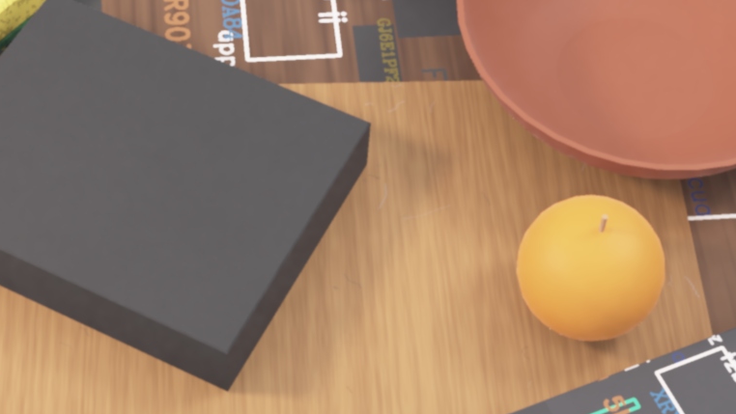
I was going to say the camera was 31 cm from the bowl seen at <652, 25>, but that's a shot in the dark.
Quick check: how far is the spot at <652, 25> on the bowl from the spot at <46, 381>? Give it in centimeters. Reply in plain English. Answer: My estimate is 36.2 cm.
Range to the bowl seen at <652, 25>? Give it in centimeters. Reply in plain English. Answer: 92.9 cm, roughly.
